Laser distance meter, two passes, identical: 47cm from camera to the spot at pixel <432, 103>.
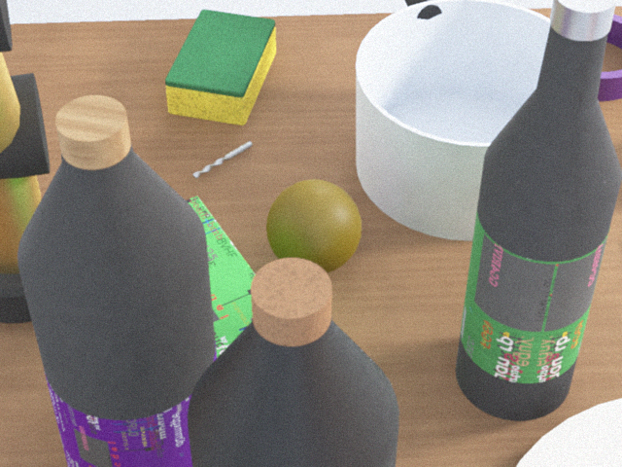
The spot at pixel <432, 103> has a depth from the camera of 47cm.
